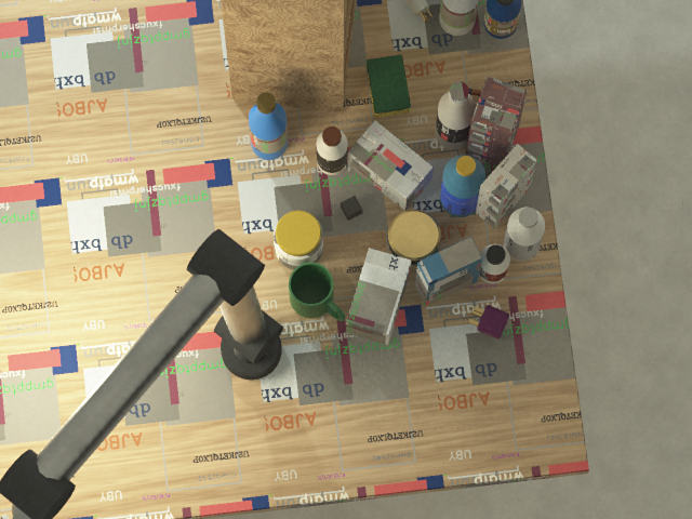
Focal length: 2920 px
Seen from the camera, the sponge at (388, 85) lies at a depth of 474 cm.
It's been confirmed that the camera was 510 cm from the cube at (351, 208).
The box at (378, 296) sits 501 cm from the camera.
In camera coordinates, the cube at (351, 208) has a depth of 510 cm.
